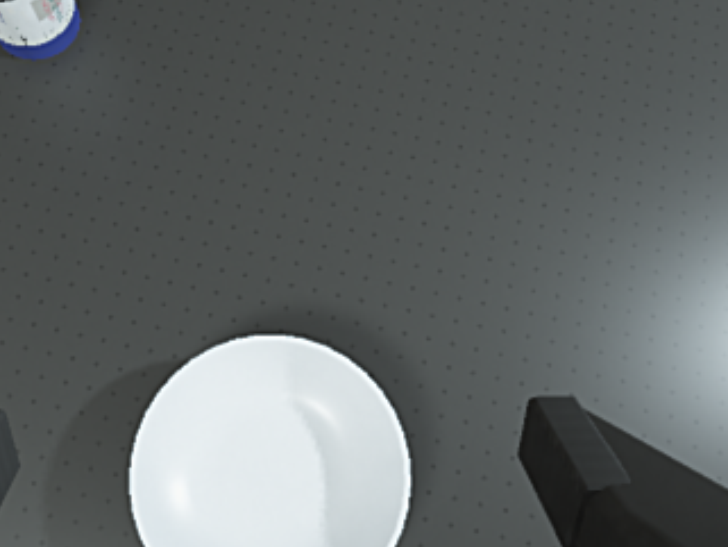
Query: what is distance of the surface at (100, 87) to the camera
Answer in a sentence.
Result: The surface at (100, 87) is at a depth of 432 mm.
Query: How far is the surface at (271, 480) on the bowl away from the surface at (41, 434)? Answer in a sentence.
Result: The vector from the surface at (271, 480) on the bowl to the surface at (41, 434) has a length of 138 mm.
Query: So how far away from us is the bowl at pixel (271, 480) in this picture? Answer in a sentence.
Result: The bowl at pixel (271, 480) has a depth from the camera of 365 mm.
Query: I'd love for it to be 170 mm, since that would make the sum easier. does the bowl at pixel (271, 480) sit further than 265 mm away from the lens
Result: Yep.
